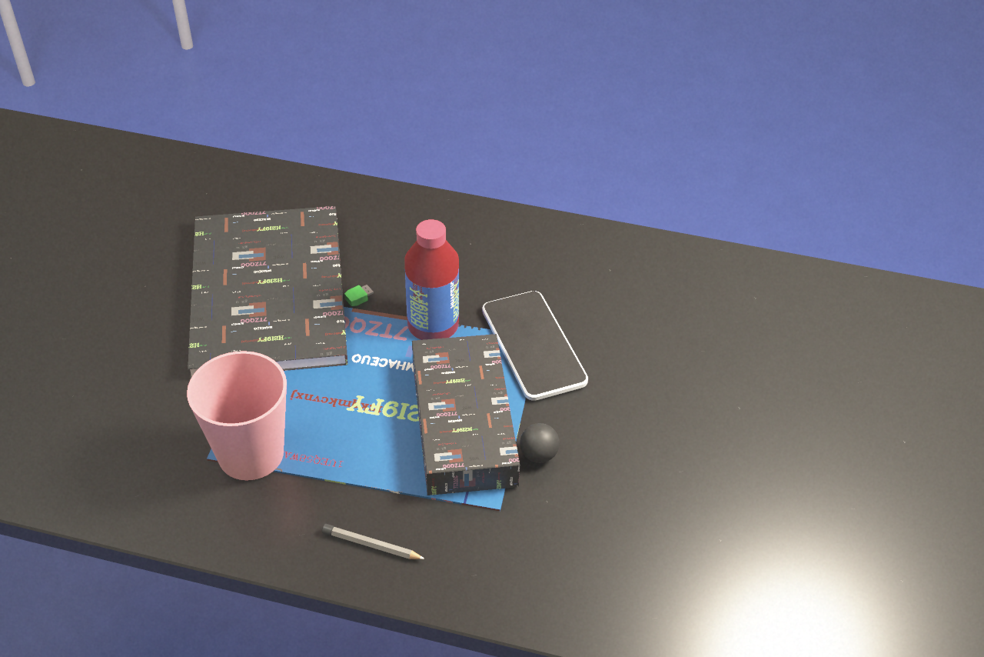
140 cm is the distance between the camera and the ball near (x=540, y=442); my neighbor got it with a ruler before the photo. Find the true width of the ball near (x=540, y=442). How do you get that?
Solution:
Distance from the camera: about 140.0 cm (from the question)
Opposite edges: (525, 429), (553, 456)
Size in pixels = sqrt((553 - 525)^2 + (456 - 429)^2) = 39 px
Focal length: about 1170 px
Actual size = distance from the camera * size in pixels / focal length = 140.0 * 39 / 1170 = 4.7 cm
